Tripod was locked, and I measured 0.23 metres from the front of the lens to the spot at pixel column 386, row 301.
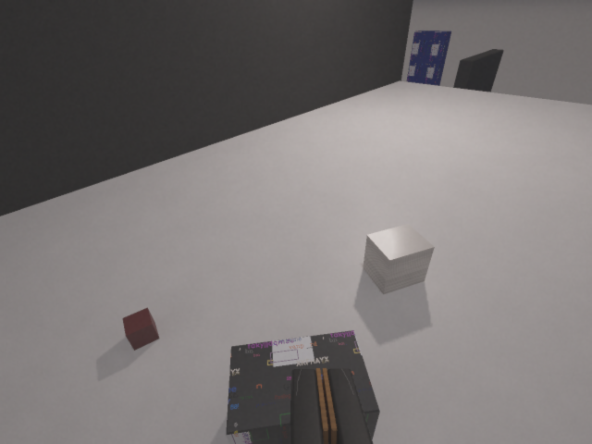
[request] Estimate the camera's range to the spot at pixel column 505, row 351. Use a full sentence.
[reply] The spot at pixel column 505, row 351 has a depth from the camera of 0.193 metres.
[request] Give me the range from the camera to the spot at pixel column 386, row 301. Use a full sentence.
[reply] Seen from the camera, the spot at pixel column 386, row 301 lies at a depth of 0.23 metres.
